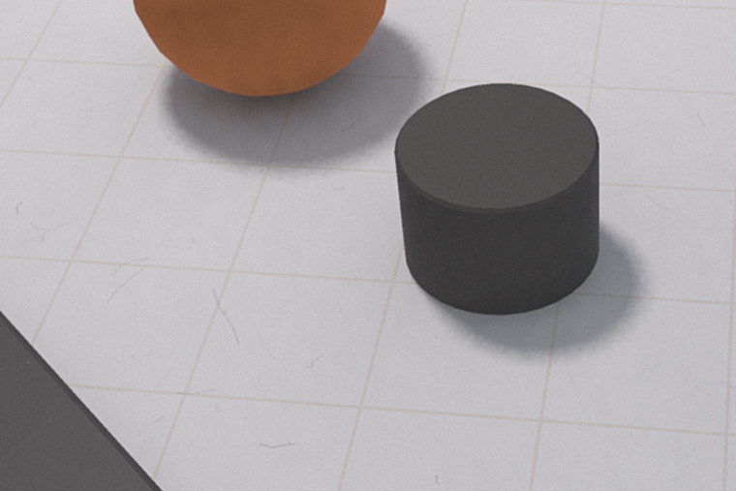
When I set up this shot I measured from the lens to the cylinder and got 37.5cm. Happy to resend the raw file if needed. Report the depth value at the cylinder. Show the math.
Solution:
Depth = 37.5 cm (from the question)
Answer: 37.5 cm
